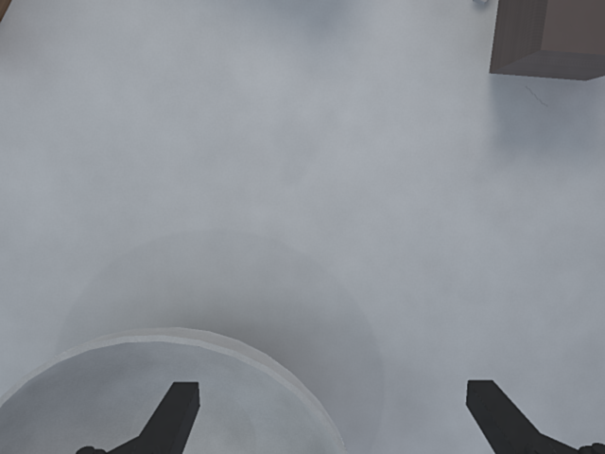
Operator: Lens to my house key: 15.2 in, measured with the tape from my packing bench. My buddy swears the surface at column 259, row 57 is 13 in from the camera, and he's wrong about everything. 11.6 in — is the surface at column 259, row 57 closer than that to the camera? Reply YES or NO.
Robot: YES.
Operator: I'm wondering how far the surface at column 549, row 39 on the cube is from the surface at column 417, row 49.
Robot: Roughly 2.8 in.
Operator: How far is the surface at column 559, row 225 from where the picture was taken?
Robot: Roughly 10.4 in.
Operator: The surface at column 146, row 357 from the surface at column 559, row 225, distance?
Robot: Roughly 10.1 in.
